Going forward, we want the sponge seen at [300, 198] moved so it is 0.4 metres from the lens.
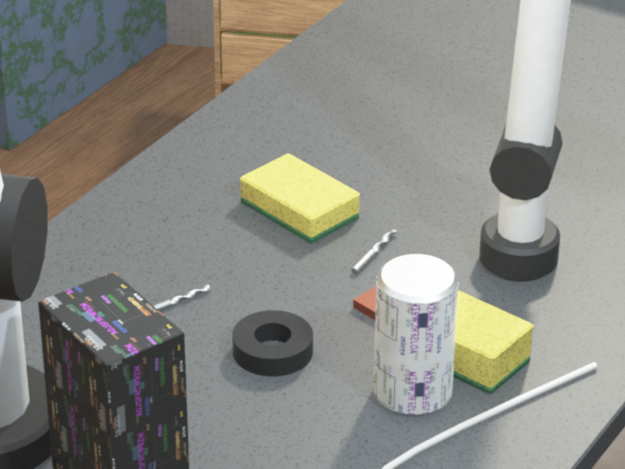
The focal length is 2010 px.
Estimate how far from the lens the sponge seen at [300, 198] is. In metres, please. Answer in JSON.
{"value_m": 1.88}
